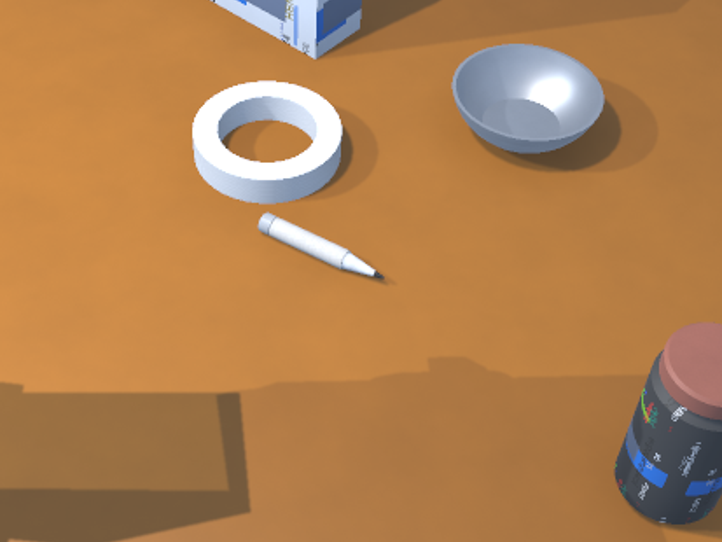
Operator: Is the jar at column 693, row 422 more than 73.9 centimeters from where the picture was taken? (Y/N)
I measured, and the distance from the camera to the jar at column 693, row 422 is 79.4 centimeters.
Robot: Y
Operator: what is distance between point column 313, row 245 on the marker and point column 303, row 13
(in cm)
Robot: 29.3 centimeters
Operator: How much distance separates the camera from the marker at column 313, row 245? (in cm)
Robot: 103.7 centimeters
